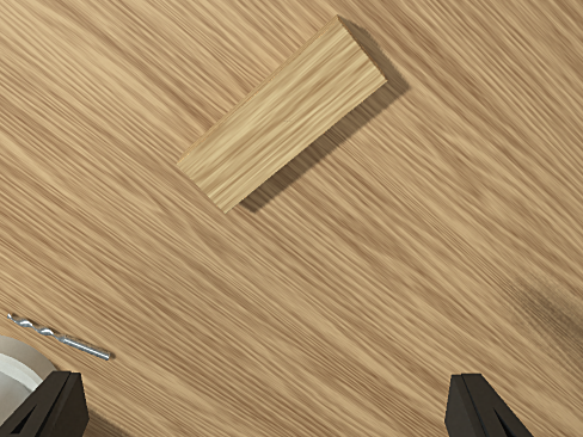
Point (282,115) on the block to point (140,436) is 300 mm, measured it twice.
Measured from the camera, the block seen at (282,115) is 343 mm away.
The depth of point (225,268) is 415 mm.
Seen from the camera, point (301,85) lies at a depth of 336 mm.
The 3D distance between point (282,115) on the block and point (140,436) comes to 300 mm.
